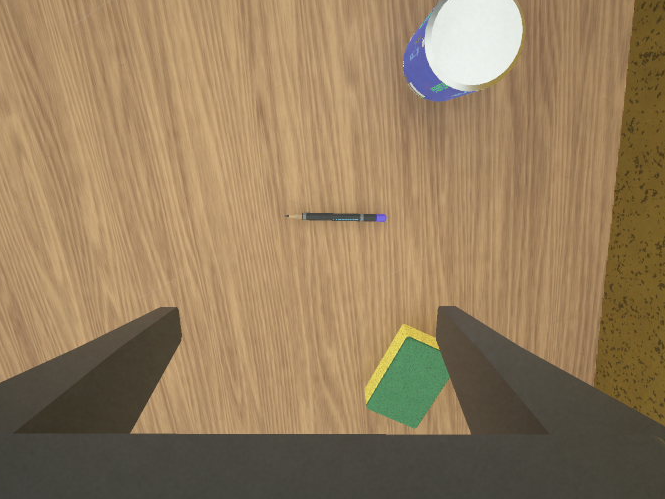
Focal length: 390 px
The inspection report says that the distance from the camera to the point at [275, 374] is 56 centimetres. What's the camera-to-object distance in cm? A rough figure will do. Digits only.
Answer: 56
